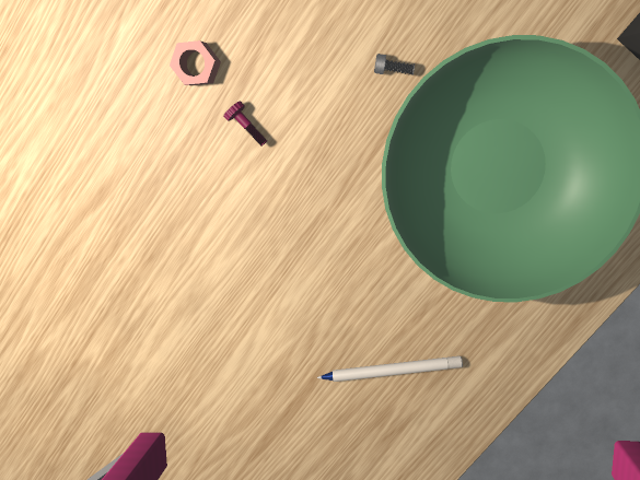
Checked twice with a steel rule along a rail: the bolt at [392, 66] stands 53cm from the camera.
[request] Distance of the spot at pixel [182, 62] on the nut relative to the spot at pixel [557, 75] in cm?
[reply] I get 36.9cm.
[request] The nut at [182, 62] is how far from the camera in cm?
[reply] The camera is 55.5cm from the nut at [182, 62].
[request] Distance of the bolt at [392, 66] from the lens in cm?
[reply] 53cm.
